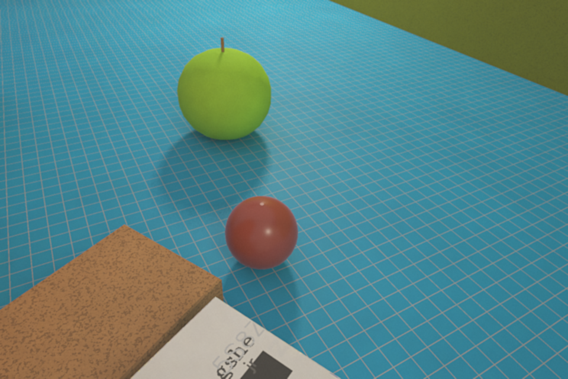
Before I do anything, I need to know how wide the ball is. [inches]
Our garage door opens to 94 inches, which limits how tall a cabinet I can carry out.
about 1.5 inches
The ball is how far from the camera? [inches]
about 7.9 inches
